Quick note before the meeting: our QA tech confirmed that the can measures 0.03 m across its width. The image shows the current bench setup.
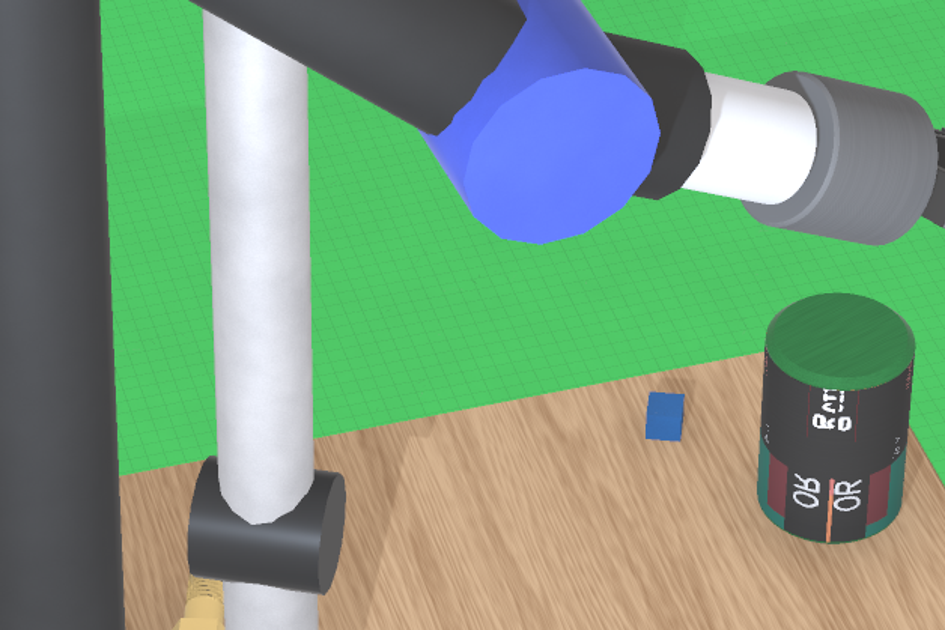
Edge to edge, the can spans 0.03 m.
